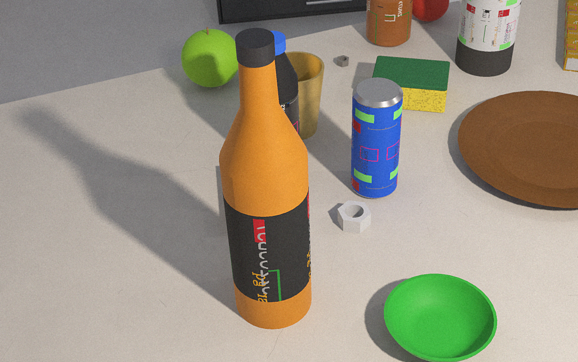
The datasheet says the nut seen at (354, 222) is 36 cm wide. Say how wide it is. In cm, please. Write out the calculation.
36 cm can't be right, so I'll go by the picture.
Distance: about 87.9 cm
Opposite edges: (337, 214), (370, 218)
Size in the image = sqrt((370 - 337)^2 + (218 - 214)^2) = 33 px
Focal length: about 810 px
Physical size = distance * size in the image / focal length = 87.9 * 33 / 810 = 3.6 cm
